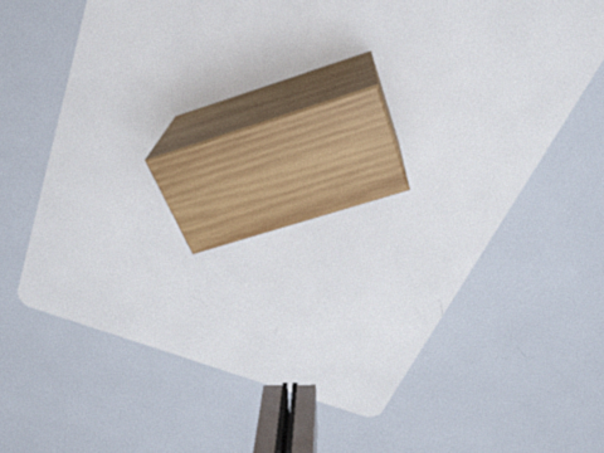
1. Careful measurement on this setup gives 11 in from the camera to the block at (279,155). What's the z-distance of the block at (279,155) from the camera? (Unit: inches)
11 in.
